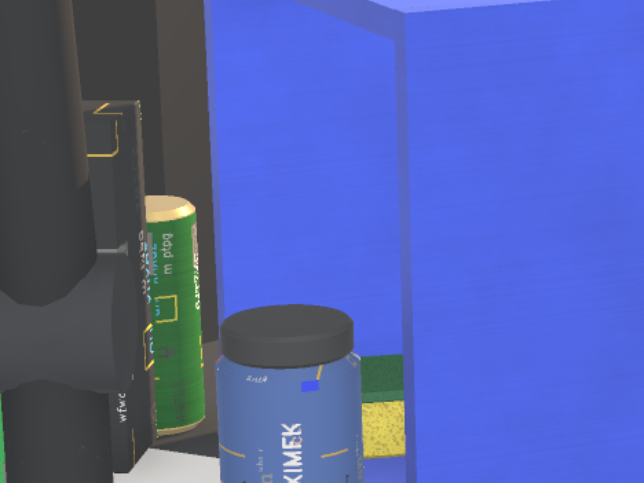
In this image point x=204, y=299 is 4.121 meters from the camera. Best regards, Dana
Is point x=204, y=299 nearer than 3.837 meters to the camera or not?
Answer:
No.
